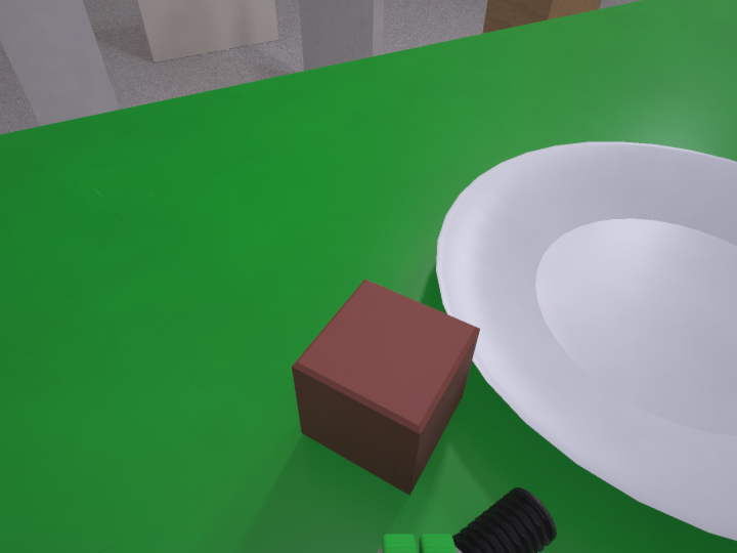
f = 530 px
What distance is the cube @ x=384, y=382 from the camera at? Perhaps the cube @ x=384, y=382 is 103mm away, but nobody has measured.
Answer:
The cube @ x=384, y=382 sits about 141mm away.
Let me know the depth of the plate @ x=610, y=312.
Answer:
It's roughly 207mm from the lens.
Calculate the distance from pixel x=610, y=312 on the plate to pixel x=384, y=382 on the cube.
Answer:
Straight line: 113mm.
